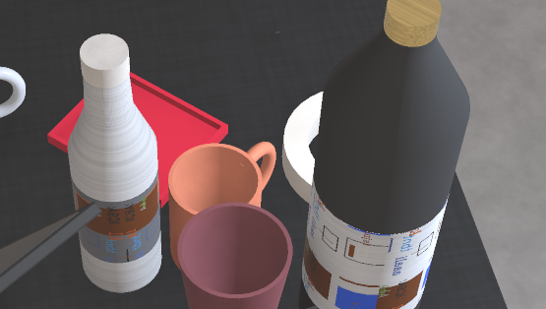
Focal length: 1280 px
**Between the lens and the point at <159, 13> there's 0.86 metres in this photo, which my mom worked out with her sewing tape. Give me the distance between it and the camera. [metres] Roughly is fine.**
0.86 metres

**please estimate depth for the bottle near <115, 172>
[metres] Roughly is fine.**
0.64 metres

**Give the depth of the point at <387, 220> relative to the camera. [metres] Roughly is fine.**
0.6 metres

